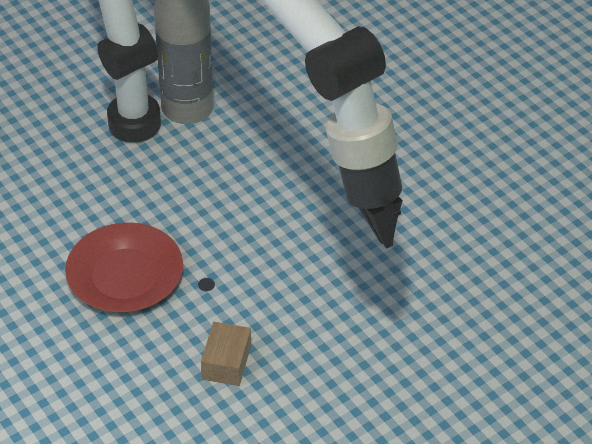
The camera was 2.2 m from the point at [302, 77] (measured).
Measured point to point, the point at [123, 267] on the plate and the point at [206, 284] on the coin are 0.1 m apart.
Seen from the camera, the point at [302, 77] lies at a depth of 2.2 m.
